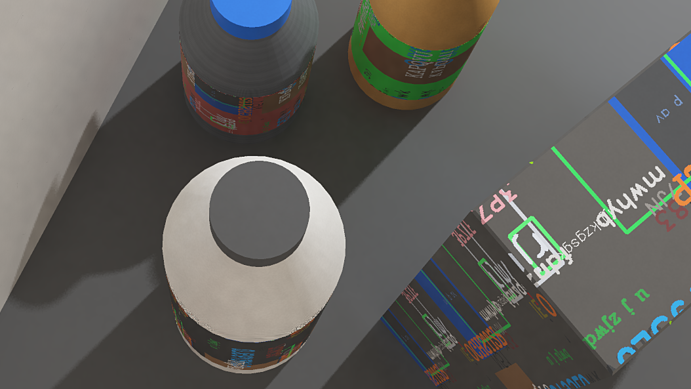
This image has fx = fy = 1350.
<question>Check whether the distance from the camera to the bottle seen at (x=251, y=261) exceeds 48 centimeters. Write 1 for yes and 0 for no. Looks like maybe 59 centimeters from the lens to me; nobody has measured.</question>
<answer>0.</answer>
